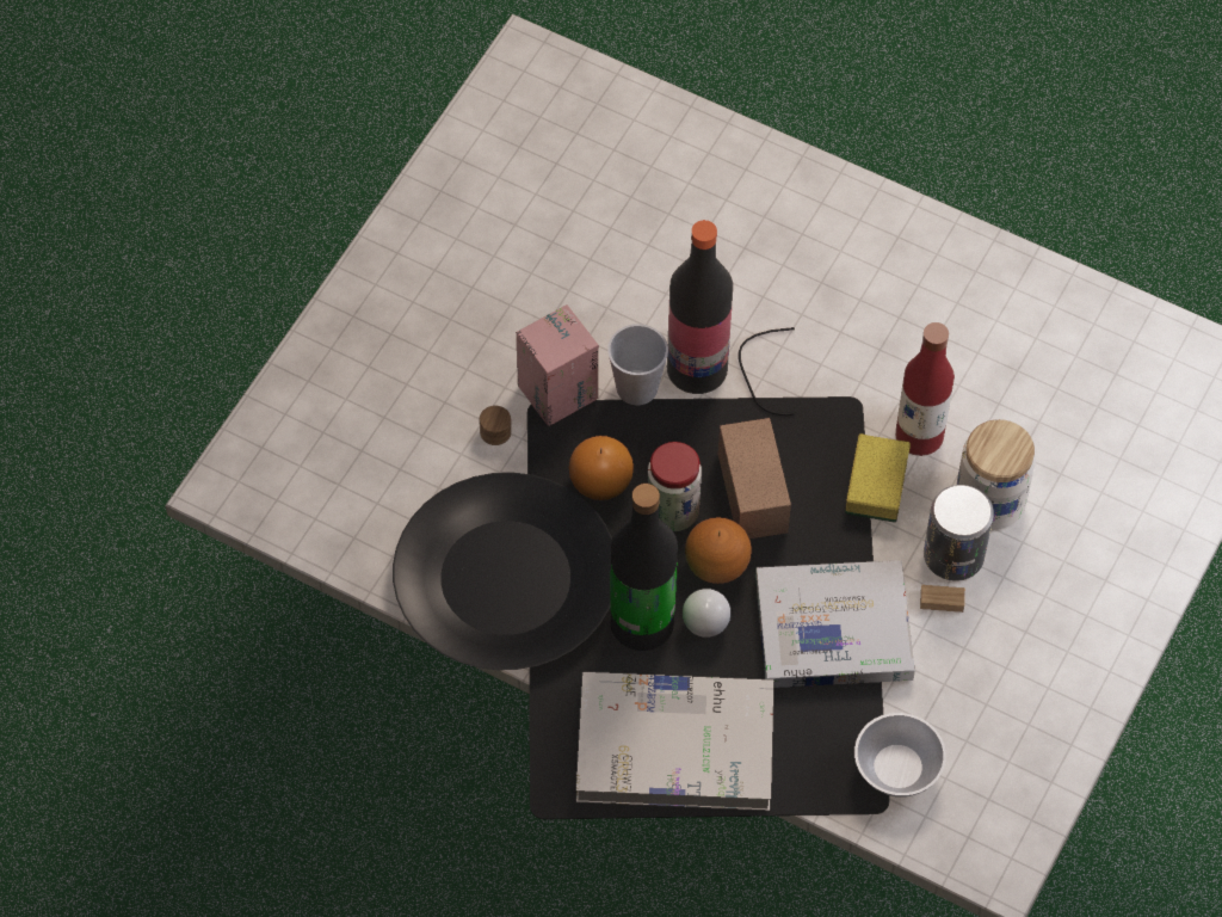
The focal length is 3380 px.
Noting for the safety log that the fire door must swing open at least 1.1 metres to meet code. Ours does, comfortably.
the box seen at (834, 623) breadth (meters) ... 0.17
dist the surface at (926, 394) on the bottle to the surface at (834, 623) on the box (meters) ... 0.29
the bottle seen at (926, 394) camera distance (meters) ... 4.02
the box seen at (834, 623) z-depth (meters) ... 3.99
